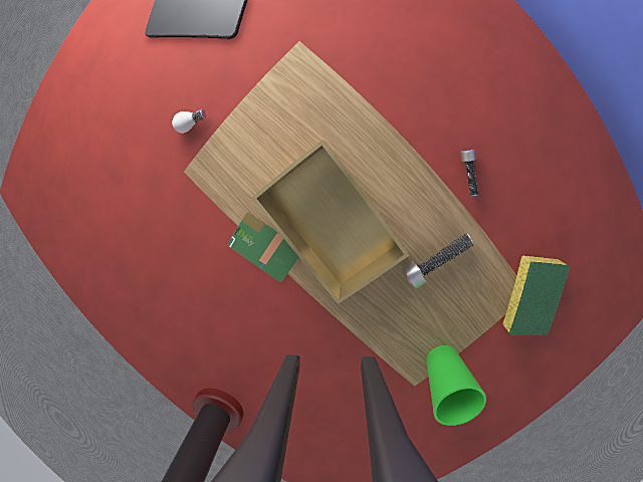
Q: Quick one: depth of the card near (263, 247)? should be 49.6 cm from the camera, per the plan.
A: ~39.8 cm
